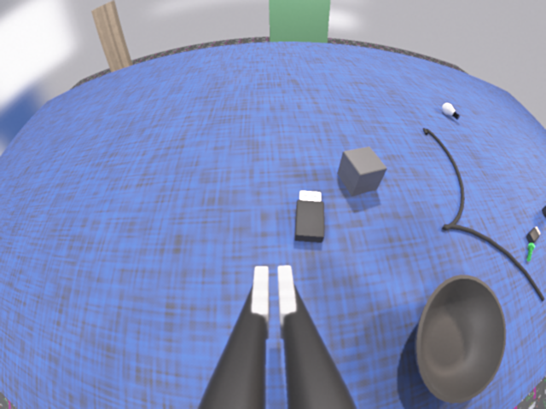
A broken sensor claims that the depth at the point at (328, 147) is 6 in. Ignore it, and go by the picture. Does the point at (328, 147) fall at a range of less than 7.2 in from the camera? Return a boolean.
False

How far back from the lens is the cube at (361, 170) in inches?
6.9

